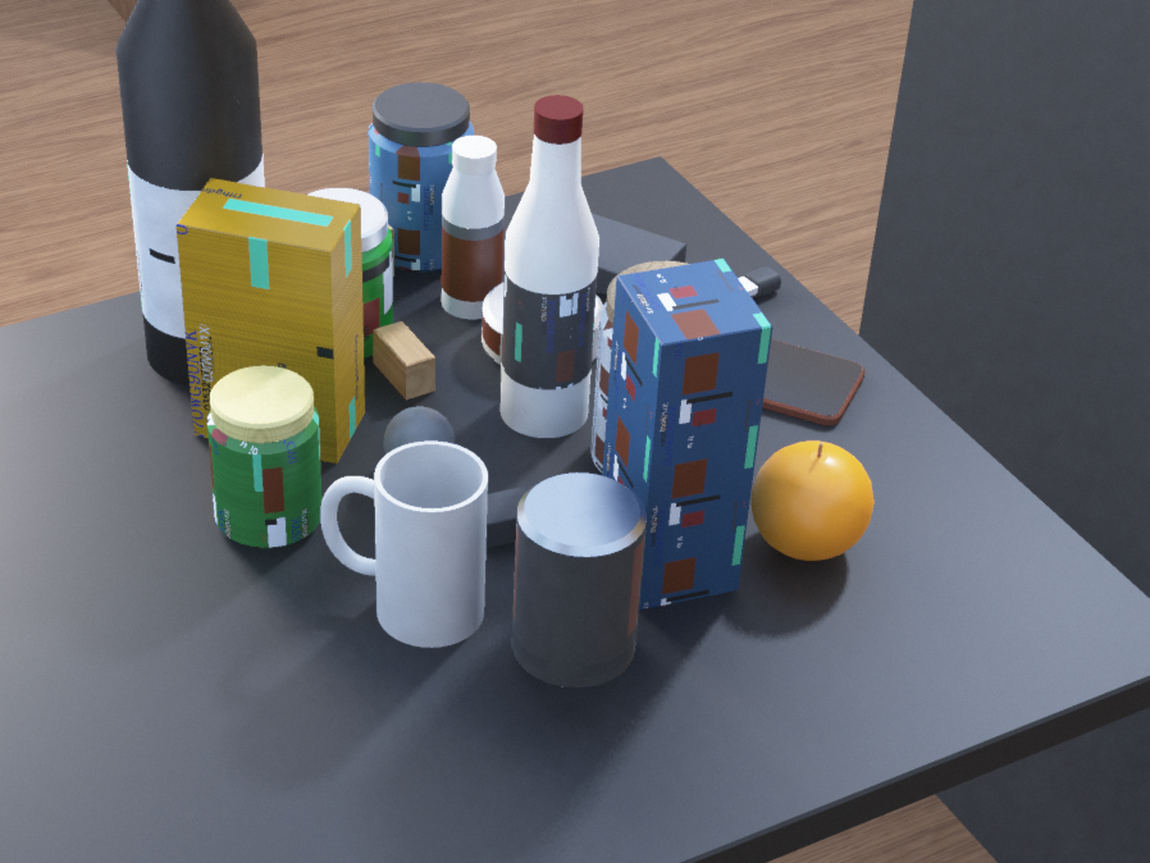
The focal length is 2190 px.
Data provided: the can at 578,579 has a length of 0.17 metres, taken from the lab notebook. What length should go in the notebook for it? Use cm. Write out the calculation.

Actual size = 17.0 cm, as given
No estimate is needed, so the answer is 17.0 cm.
